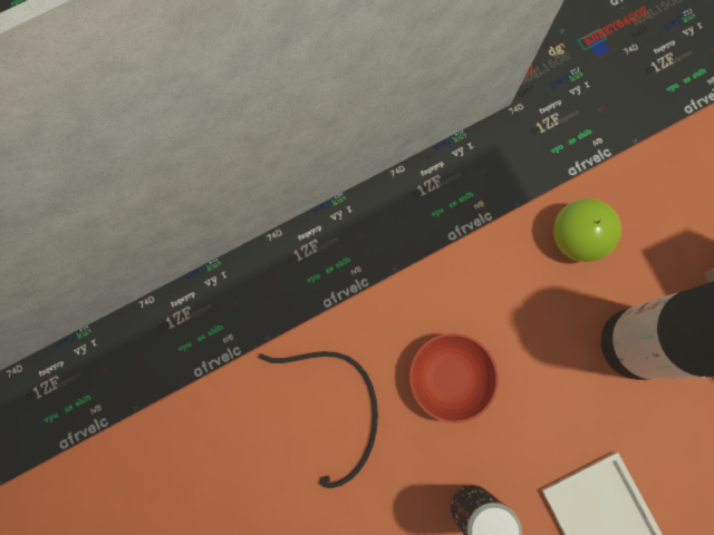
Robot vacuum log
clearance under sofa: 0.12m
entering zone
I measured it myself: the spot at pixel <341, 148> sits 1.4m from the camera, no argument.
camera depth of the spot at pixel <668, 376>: 0.695m
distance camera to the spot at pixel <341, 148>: 1.4m
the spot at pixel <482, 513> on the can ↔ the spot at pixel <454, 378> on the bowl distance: 0.191m
